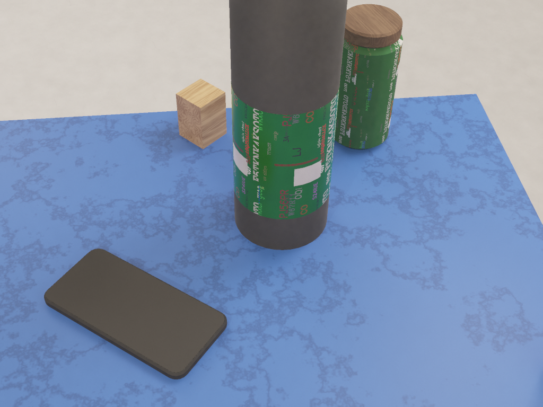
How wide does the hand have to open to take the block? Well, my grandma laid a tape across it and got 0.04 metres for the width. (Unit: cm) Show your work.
Physical size ≈ 4.0 cm (from the question)
So the width is 4.0 cm.
